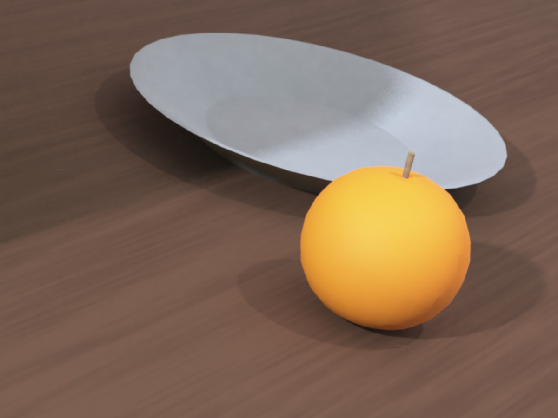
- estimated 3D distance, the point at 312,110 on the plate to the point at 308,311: 215mm
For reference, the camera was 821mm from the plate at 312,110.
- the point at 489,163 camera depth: 762mm
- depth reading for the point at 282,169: 697mm
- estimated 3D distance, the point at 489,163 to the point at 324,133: 85mm
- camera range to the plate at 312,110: 821mm
